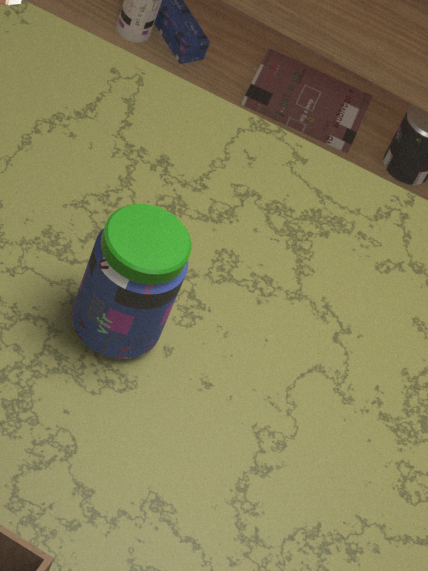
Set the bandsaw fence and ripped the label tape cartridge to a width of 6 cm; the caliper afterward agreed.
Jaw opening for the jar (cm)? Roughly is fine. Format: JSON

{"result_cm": 6}

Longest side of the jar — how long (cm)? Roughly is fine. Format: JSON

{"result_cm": 11}

